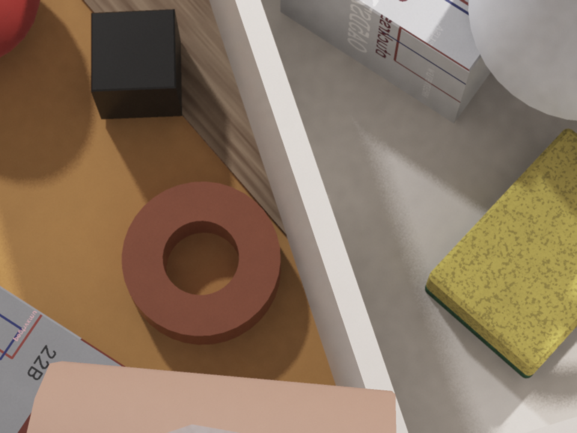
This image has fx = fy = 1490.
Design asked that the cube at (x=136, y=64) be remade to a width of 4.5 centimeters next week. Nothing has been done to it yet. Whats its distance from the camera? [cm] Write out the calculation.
True span ≈ 3.8 cm
Opposite edges: (91, 66), (180, 62)
Span in the image = √((180 − 91)² + (66 − 62)²) = 89 px
Depth = focal length × true span ÷ span in the image = 1490 × 3.8 ÷ 89 = 63.6 cm
